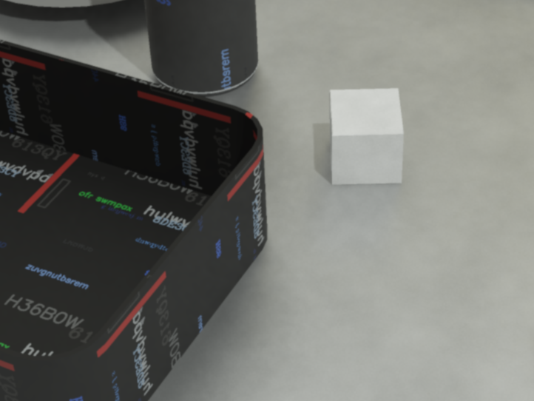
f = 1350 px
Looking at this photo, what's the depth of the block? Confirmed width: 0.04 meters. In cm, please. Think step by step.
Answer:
Actual span = 4.0 cm (from the question)
Edge pixels: (330, 137), (403, 135)
Span in the image = √((403 − 330)² + (137 − 135)²) = 73 px
Distance from the camera = focal length × actual span / span in the image = 1350 × 4.0 / 73 = 74.0 cm
